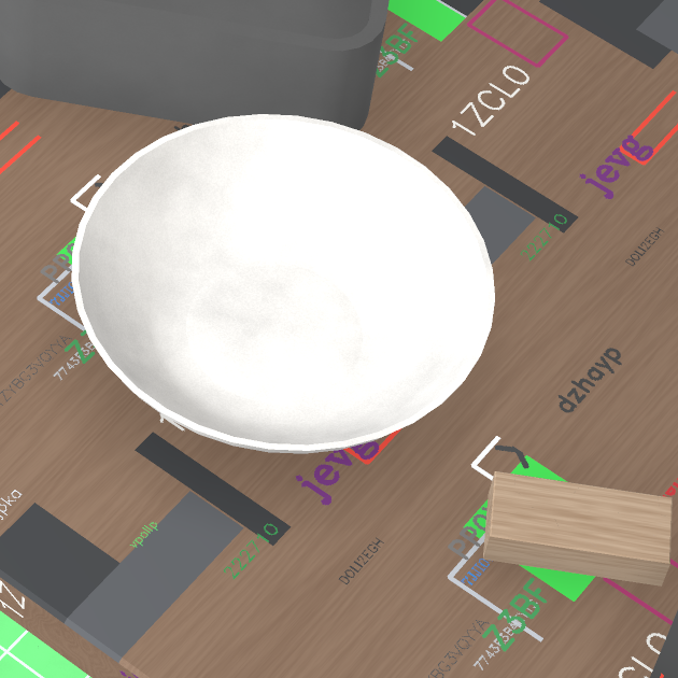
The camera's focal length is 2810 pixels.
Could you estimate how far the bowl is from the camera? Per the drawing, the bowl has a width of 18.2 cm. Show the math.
True span = 18.2 cm (given)
Edges: (72, 284), (493, 284)
Span in the image = 493 − 72 = 421 px
Distance = focal length × true span ÷ span in the image = 2810 × 18.2 ÷ 421 = 121.5 cm
